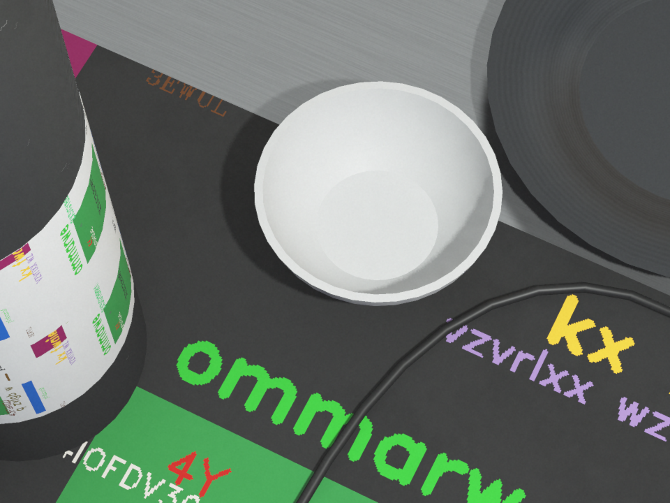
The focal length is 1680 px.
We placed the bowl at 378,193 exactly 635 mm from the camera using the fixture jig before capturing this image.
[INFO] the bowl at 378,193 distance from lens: 635 mm
